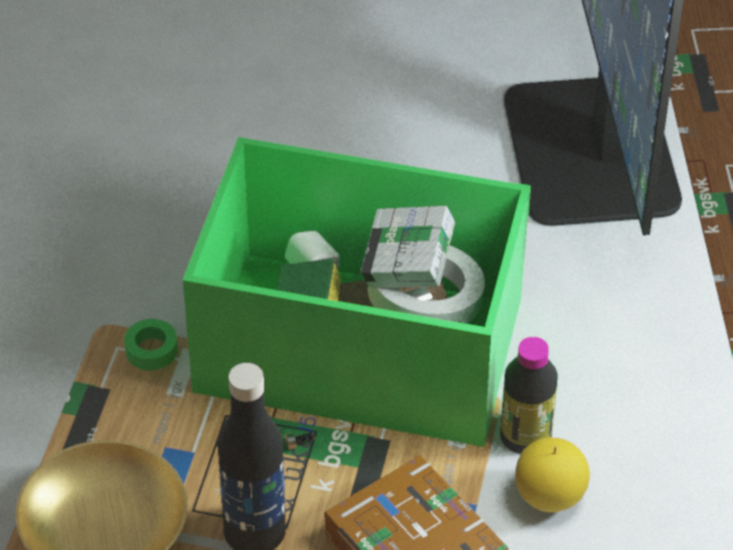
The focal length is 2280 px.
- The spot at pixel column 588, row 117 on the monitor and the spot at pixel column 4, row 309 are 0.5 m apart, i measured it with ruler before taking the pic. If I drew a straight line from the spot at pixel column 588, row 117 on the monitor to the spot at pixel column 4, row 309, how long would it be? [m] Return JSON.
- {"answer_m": 0.5}
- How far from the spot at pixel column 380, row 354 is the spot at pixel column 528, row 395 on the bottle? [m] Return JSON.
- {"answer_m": 0.1}
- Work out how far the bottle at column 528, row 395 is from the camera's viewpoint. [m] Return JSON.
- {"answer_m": 1.6}
